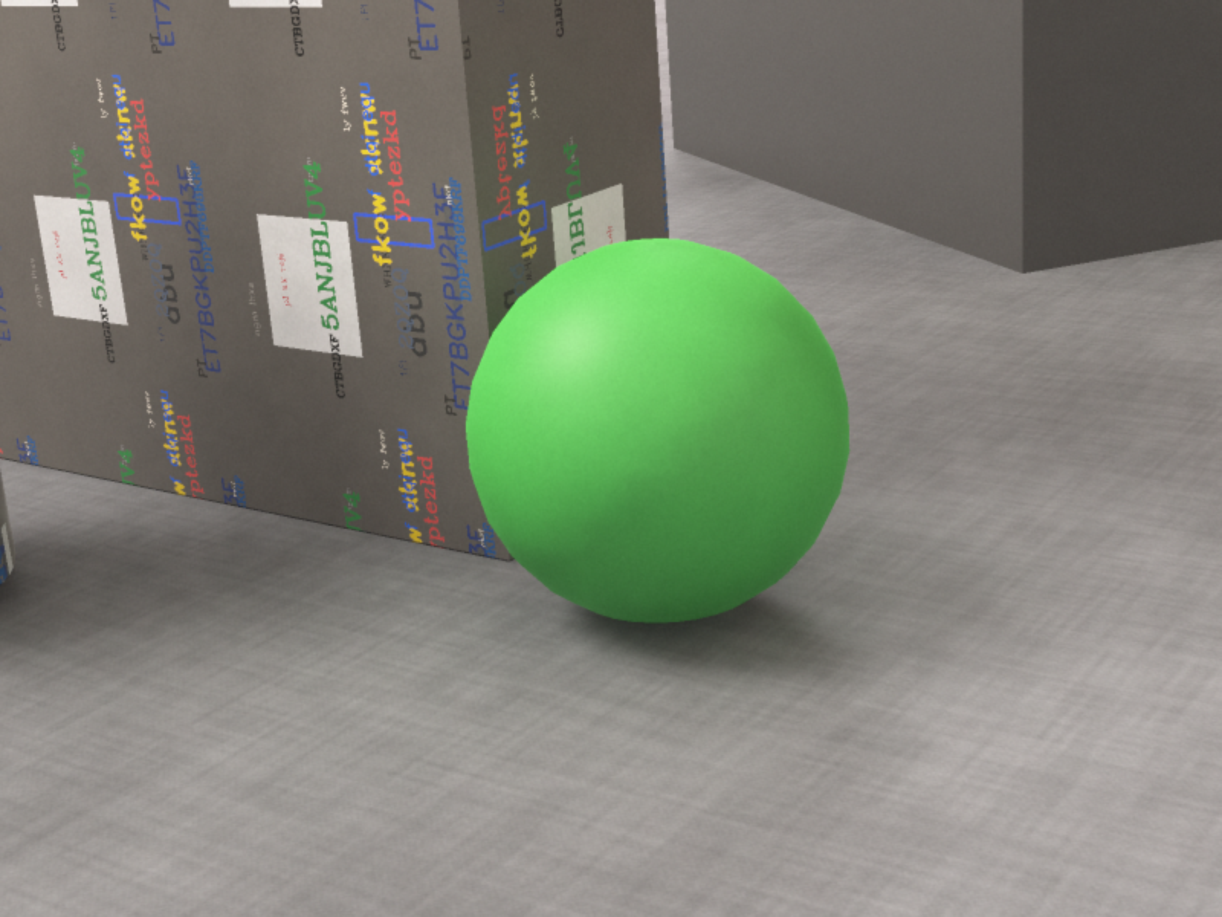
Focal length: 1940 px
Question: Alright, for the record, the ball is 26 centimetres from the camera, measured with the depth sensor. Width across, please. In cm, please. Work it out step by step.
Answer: Depth ~ 26.0 cm (as stated)
Edge pixels: (523, 296), (793, 566)
Apparent size = sqrt((793 - 523)**2 + (566 - 296)**2) = 382 px
Actual size = depth * apparent size / focal length = 26.0 * 382 / 1940 = 5.1 cm
